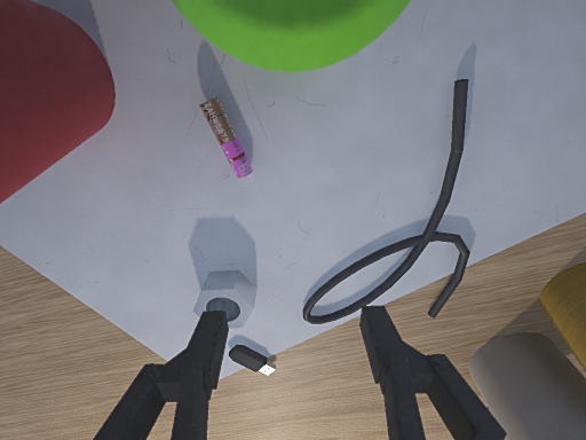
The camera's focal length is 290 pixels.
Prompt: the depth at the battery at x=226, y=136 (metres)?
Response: Roughly 0.157 m

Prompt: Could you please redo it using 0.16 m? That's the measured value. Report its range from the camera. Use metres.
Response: 0.16 m

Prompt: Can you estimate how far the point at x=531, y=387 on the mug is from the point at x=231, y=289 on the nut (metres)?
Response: Roughly 0.234 m

